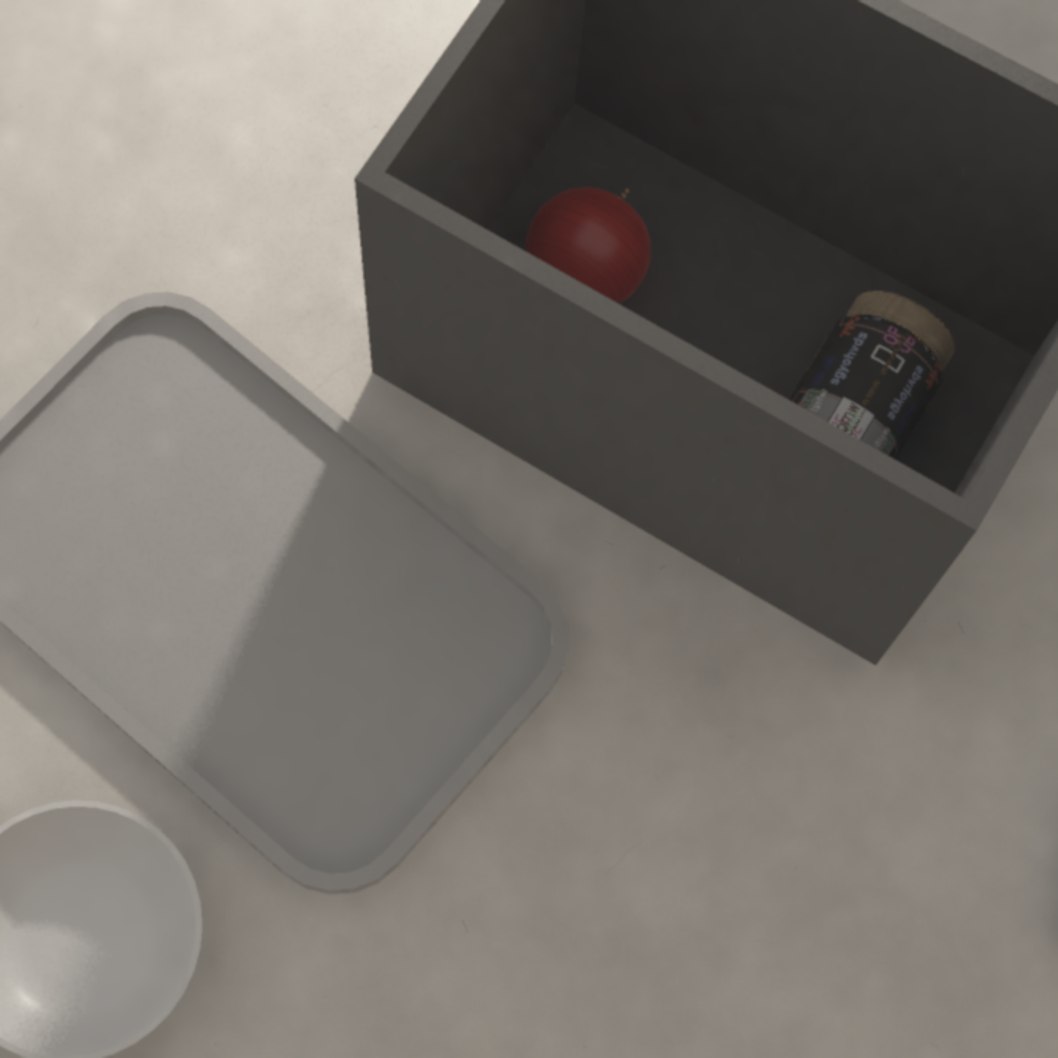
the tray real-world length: 305mm.
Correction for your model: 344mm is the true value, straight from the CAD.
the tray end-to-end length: 344mm.
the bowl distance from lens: 1179mm.
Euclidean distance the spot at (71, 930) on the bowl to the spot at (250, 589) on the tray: 214mm.
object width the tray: 217mm.
